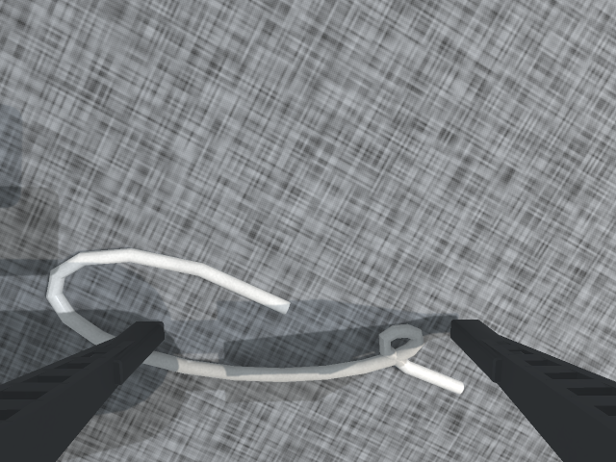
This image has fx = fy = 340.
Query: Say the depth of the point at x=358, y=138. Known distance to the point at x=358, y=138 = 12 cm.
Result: 12 cm.
